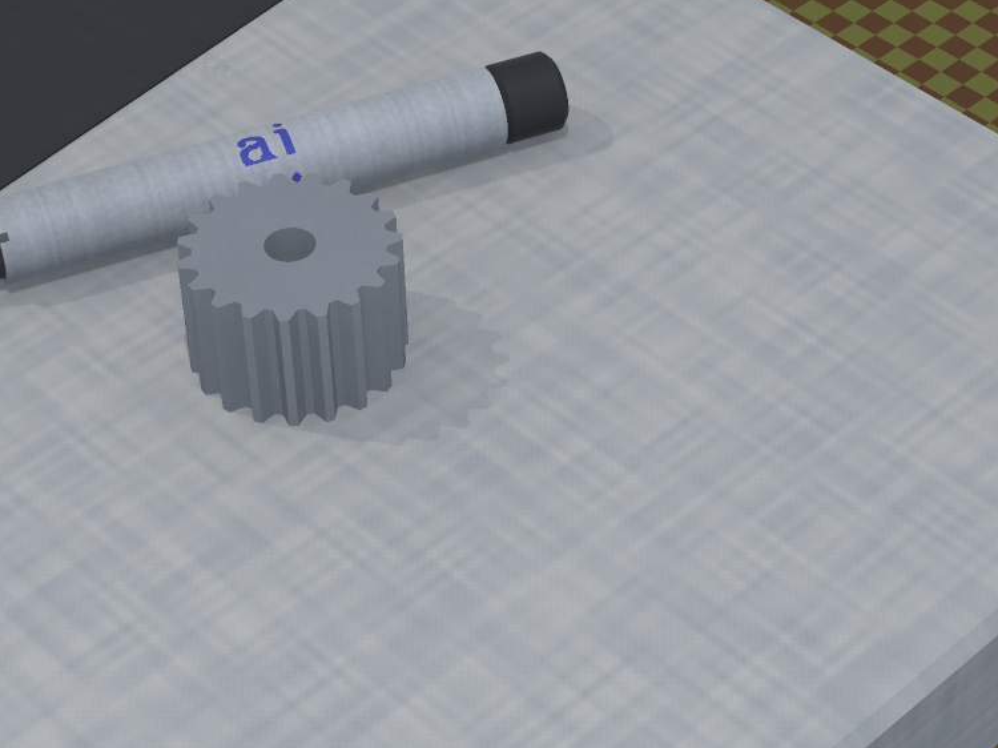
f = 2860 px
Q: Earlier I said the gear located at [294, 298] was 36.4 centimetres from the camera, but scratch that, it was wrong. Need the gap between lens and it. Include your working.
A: Actual size ~ 3.0 cm
Edges: (182, 306), (404, 292)
Size in the image = sqrt((404 - 182)**2 + (306 - 292)**2) = 222 px
Distance from the camera = focal length * actual size / size in the image = 2860 * 3.0 / 222 = 38.6 cm
